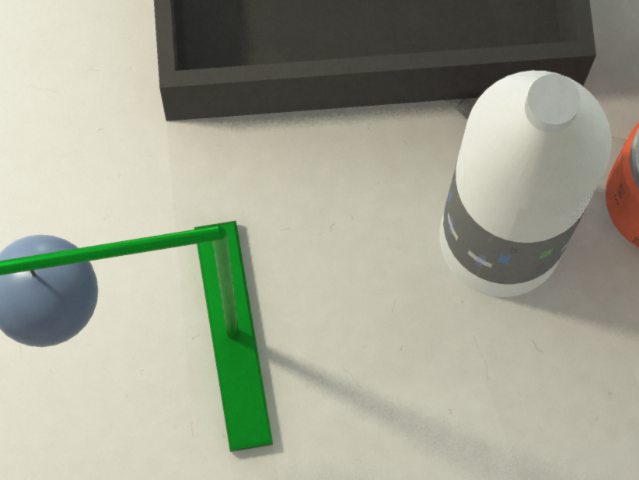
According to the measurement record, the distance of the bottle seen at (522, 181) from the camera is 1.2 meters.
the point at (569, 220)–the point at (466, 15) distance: 0.27 meters
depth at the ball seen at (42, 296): 1.17 meters
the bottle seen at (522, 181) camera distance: 1.2 meters
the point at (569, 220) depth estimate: 1.26 meters
